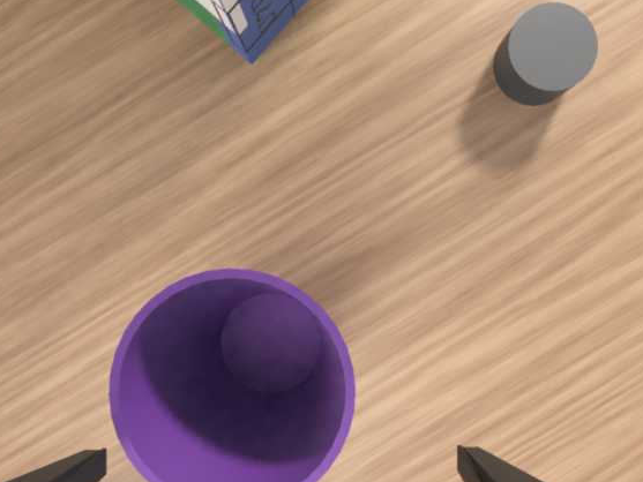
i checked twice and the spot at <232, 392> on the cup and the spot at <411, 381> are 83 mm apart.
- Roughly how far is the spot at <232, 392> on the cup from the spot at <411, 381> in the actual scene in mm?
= 83
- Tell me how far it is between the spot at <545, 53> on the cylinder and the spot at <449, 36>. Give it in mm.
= 45
